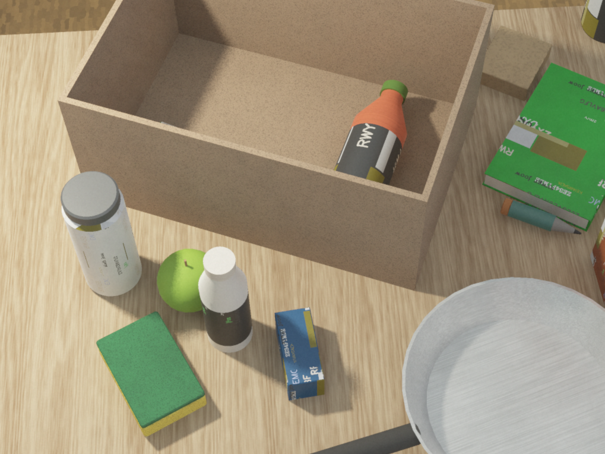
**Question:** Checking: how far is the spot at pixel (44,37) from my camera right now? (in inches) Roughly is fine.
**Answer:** 55 inches

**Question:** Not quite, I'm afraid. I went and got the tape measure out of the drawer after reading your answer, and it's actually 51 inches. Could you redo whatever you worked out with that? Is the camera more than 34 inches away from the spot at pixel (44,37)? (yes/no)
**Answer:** yes

